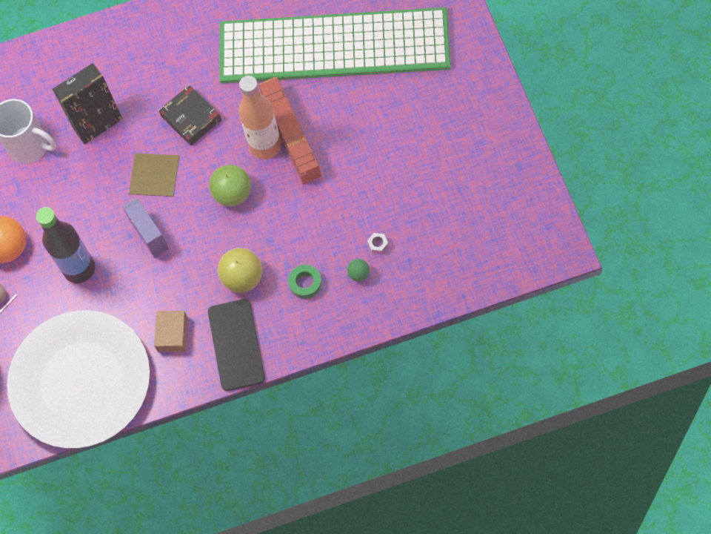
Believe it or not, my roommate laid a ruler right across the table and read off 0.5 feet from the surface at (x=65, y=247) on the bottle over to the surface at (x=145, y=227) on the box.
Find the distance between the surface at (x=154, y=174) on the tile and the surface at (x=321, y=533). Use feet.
I get 2.6 feet.
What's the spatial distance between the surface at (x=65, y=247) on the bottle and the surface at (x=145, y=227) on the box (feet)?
You said it's 0.5 feet.
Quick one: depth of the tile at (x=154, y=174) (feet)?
8.6 feet.
